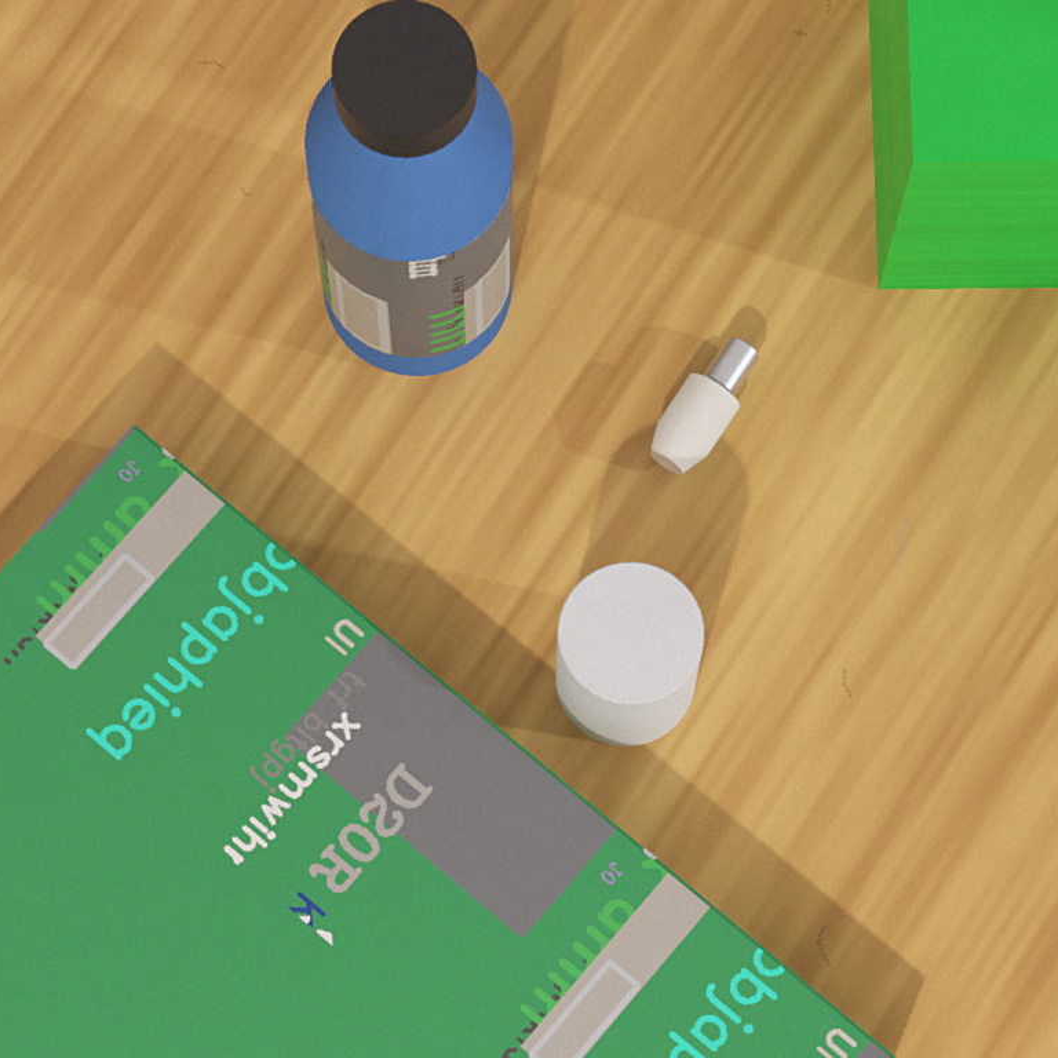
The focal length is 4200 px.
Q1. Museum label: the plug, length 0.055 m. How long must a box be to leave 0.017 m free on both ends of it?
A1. 0.089 m

